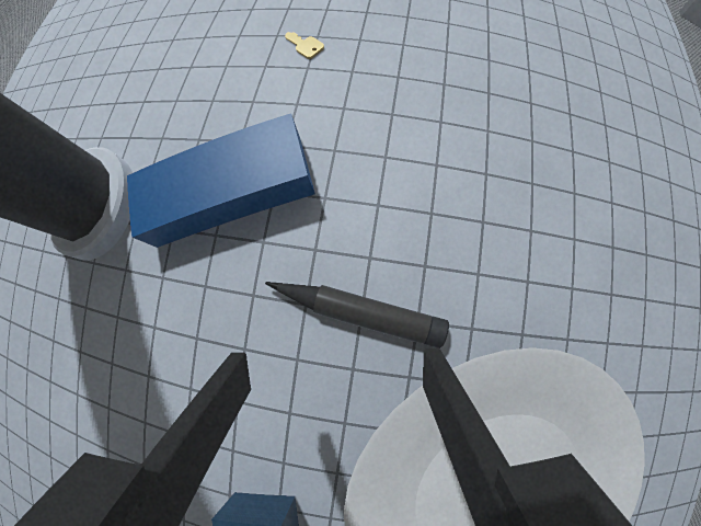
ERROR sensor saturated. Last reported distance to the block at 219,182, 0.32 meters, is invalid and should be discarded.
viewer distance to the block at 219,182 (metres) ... 0.22
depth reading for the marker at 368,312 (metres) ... 0.21
